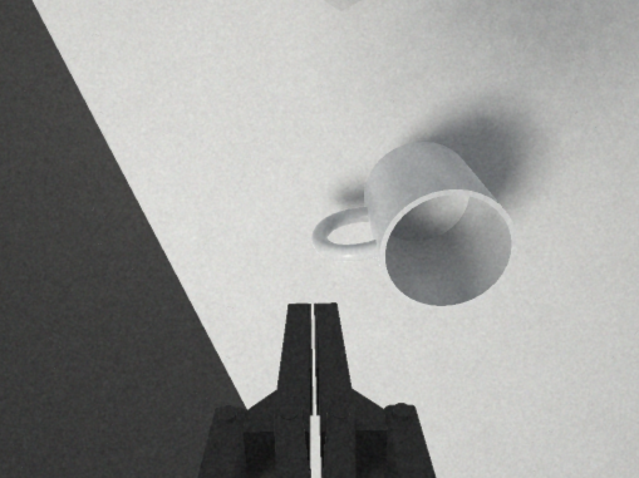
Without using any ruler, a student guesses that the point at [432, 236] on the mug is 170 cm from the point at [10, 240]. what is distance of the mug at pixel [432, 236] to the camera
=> Roughly 37.9 cm
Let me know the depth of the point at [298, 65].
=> Roughly 32.9 cm
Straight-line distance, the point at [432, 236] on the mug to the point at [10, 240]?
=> Roughly 122.8 cm
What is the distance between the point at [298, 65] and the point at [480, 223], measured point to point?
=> Roughly 14.9 cm
